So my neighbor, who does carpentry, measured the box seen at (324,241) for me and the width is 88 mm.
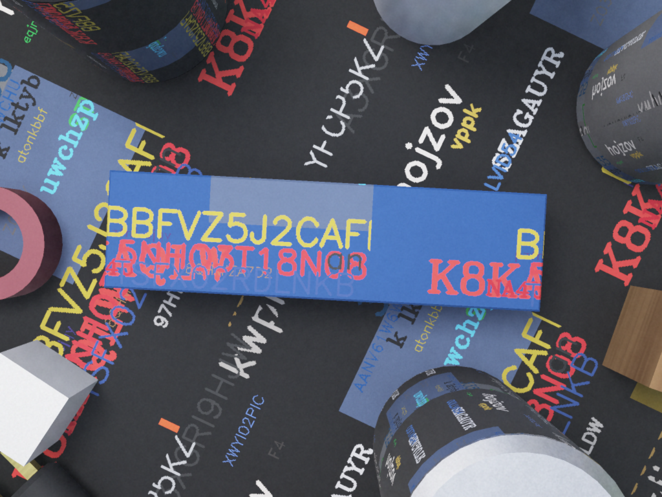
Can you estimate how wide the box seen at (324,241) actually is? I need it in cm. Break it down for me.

Actual size: about 8.8 cm (as stated)
No estimate is needed, so the answer is 8.8 cm.
